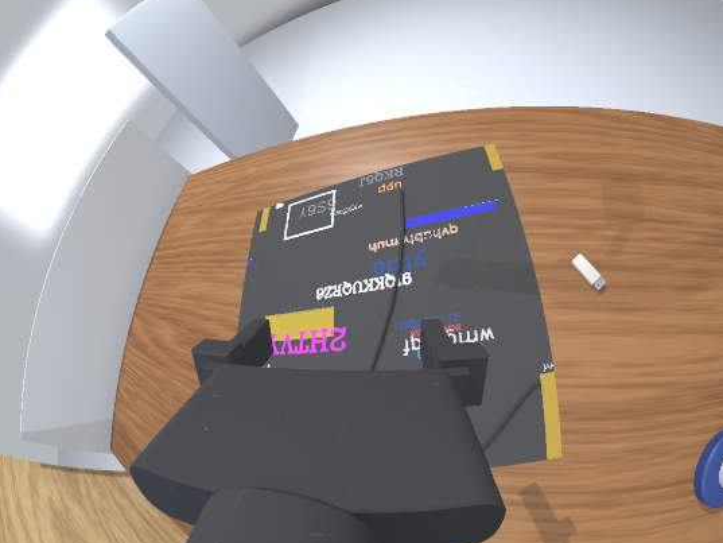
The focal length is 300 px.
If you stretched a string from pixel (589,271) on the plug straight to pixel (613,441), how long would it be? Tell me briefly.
~18.2 centimetres

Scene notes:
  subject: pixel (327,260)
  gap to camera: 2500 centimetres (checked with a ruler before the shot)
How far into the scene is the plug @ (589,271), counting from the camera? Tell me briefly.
25.8 centimetres from the camera.

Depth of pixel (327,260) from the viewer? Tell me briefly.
2500 centimetres can't be right. It looks like about 41.6 centimetres.

